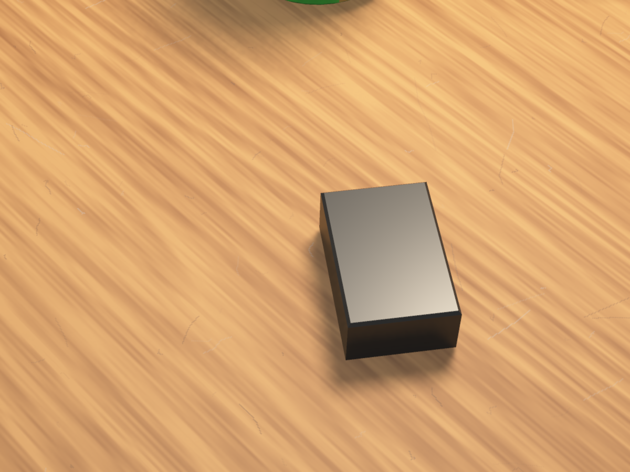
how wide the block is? About 41 mm
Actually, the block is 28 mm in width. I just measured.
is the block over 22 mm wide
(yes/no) Yes
